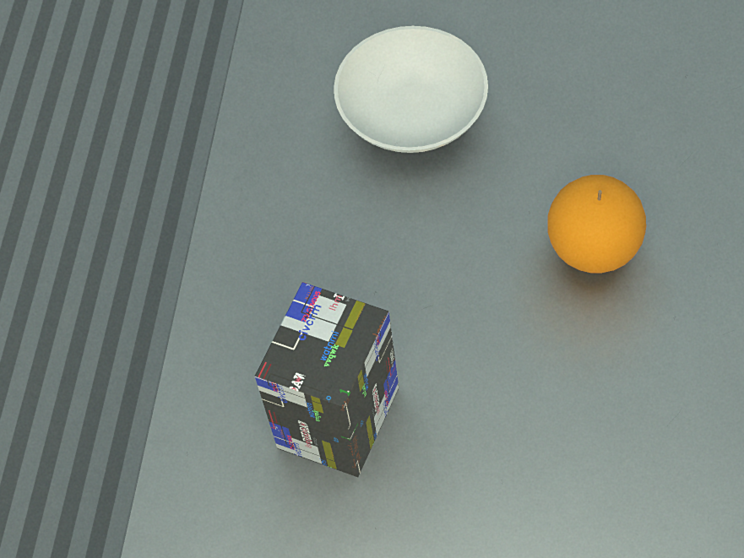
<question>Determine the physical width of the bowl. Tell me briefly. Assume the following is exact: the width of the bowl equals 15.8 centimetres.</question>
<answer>15.8 centimetres</answer>
